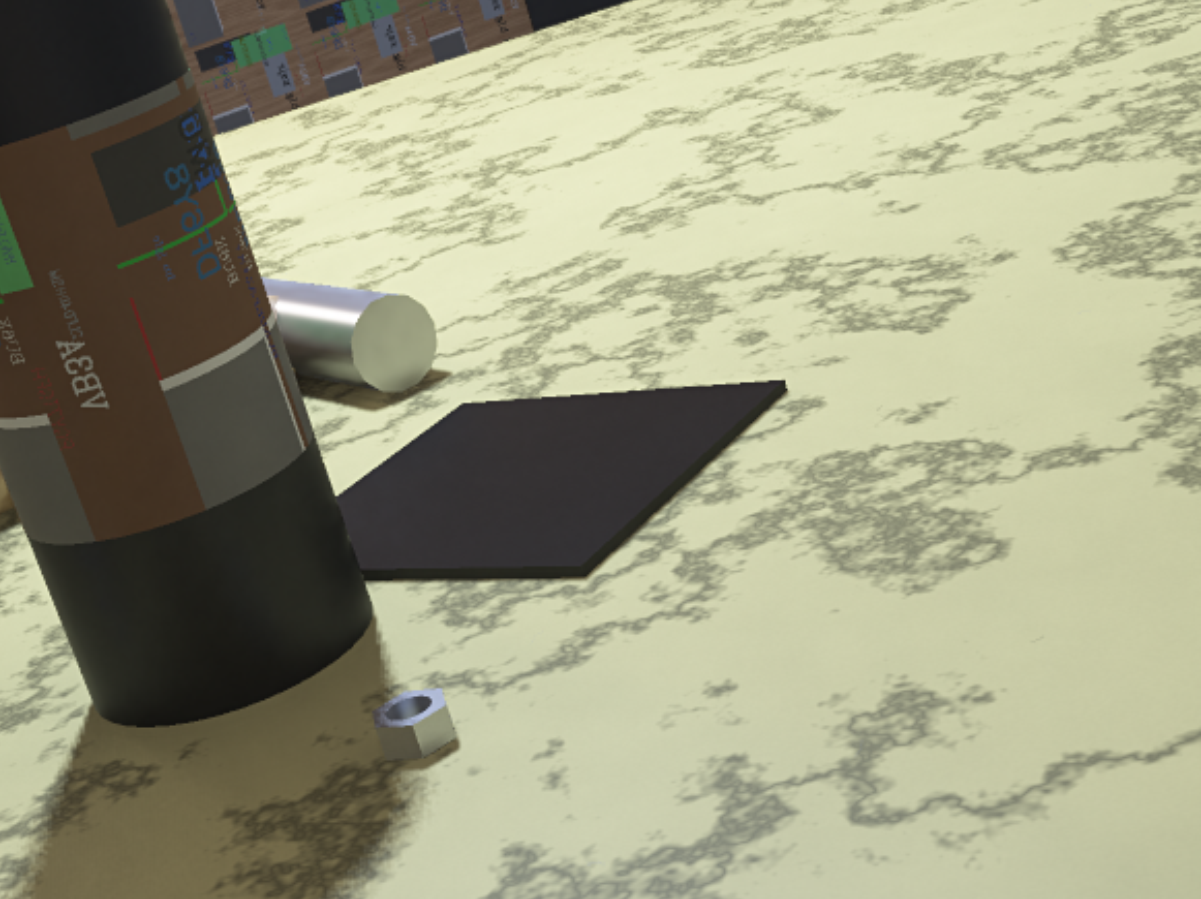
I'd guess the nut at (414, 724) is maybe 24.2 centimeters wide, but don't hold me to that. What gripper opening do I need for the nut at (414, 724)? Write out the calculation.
Depth ≈ 36.9 cm
Edges: (378, 736), (449, 713)
Span in pixels = √((449 − 378)² + (736 − 713)²) = 75 px
Focal length ≈ 2140 px
True span = depth × span in pixels ÷ focal length = 36.9 × 75 ÷ 2140 = 1.3 cm
